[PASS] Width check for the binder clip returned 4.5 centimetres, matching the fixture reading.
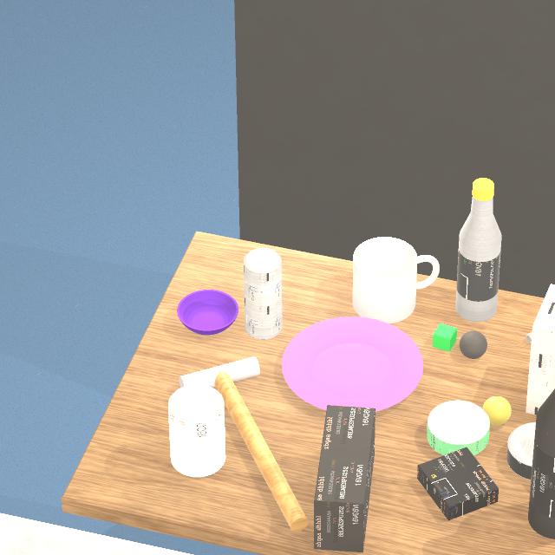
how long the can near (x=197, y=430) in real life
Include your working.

Distance ≈ 338.7 cm
Edge pixels: (195, 384), (198, 477)
Size in the image = √((198 − 195)² + (477 − 384)²) = 93 px
Focal length ≈ 2540 px
True size = distance × size in the image / focal length = 338.7 × 93 / 2540 = 12.4 cm
